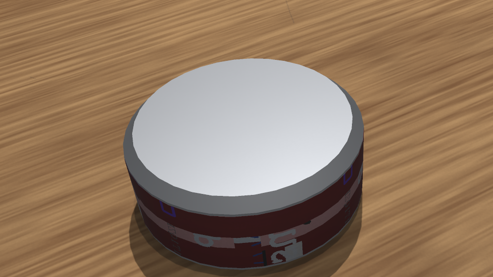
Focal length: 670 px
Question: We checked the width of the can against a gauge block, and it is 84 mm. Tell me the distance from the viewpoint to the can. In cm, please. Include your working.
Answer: Real span = 8.4 cm (given)
Edge pixels: (125, 164), (363, 164)
Apparent span = 363 − 125 = 238 px
Distance = focal length × real span ÷ apparent span = 670 × 8.4 ÷ 238 = 23.6 cm
